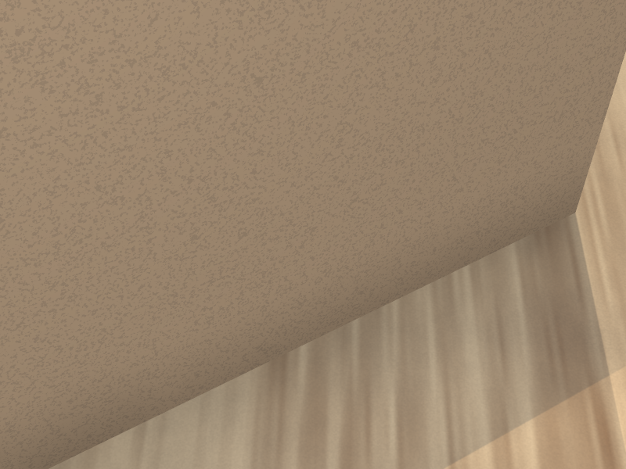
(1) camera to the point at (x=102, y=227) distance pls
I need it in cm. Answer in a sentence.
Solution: Along the camera's viewing axis, the point at (x=102, y=227) is 23.9 centimetres out.
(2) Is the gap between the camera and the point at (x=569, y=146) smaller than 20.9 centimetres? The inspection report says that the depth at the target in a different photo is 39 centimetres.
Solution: No.
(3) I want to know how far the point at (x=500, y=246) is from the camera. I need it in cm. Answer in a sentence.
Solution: The distance between the lens and the point at (x=500, y=246) is 35.5 centimetres.
